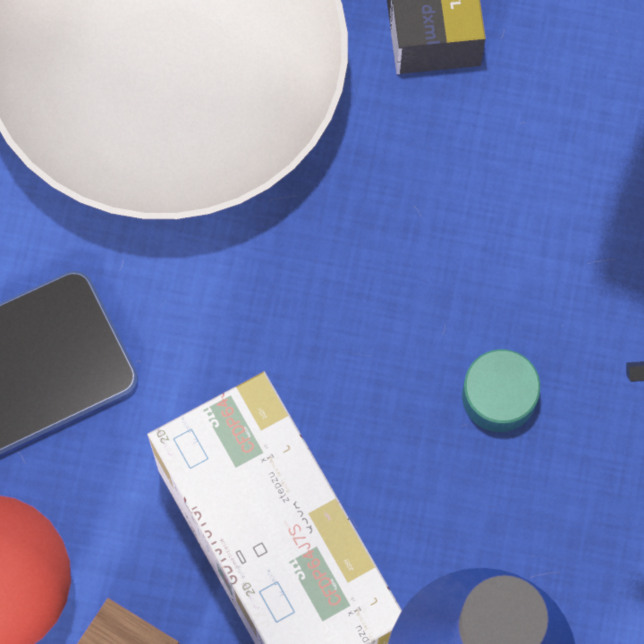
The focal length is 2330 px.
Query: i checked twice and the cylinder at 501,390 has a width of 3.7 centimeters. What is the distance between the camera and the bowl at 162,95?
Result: 116.4 centimeters
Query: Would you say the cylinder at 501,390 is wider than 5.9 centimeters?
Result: nope
